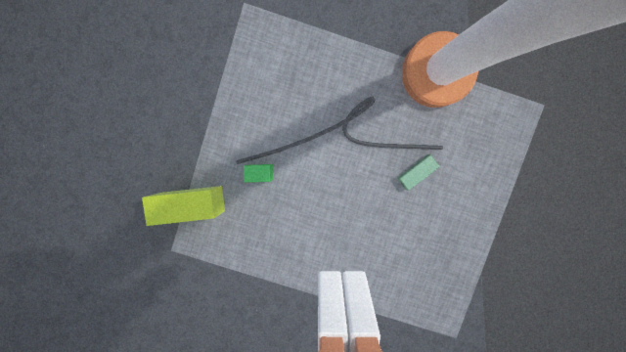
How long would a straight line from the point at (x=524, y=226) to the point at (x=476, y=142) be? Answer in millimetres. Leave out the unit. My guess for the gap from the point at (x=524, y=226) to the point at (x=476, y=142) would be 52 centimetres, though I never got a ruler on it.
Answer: 899
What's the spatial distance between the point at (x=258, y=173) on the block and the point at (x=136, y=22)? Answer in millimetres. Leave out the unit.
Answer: 250
